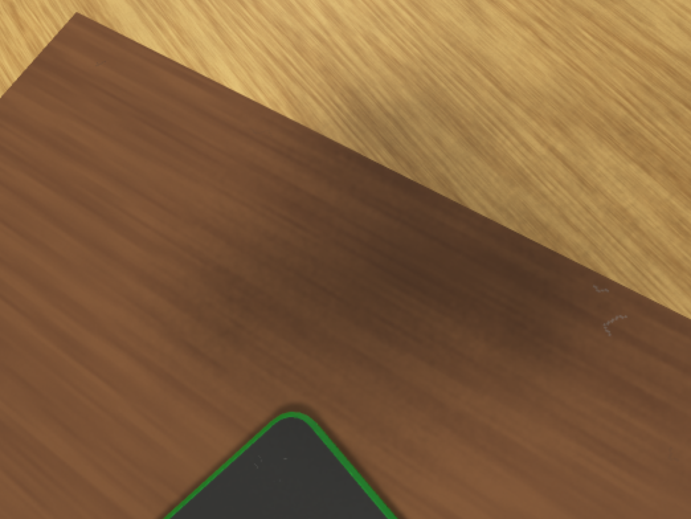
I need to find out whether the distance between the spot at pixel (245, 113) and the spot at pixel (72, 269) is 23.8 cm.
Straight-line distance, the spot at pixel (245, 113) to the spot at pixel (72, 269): 9.4 cm.
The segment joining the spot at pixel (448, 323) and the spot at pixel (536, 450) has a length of 5 cm.
